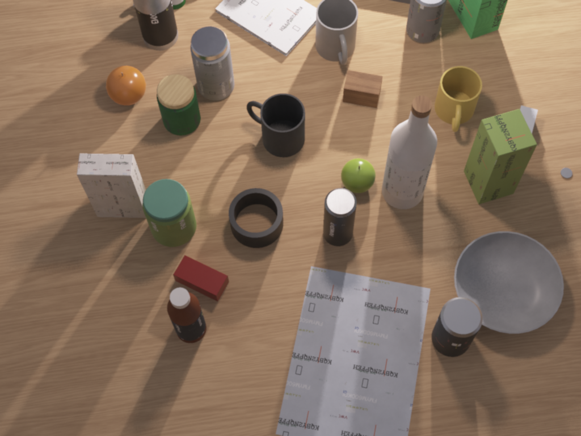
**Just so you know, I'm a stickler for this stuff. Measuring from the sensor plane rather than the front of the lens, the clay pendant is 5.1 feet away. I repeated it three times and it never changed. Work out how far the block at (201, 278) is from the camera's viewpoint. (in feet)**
5.2

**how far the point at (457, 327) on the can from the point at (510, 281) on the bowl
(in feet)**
0.7

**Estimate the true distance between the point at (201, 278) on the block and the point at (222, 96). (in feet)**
1.2

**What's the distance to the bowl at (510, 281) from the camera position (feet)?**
5.3

